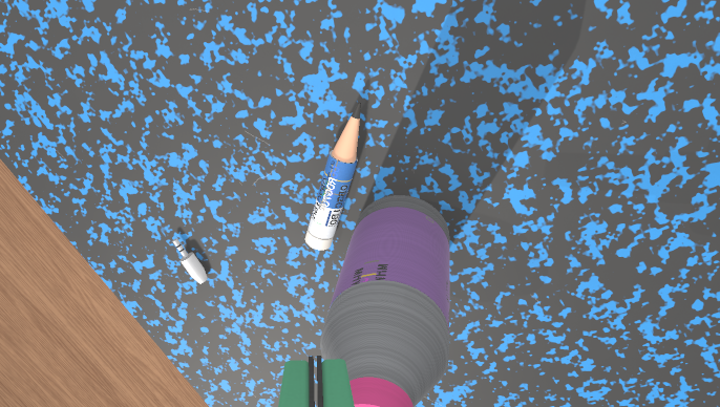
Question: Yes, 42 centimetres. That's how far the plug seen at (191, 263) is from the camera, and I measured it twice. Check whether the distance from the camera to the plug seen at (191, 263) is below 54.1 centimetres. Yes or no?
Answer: Yes.

